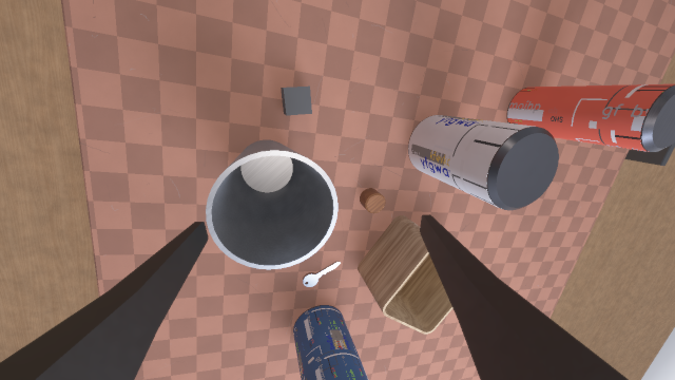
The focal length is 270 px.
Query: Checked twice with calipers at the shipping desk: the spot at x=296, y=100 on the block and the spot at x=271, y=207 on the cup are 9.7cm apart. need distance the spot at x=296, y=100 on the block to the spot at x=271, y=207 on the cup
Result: 9.7cm
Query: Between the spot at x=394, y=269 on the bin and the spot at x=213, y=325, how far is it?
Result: 21.6cm
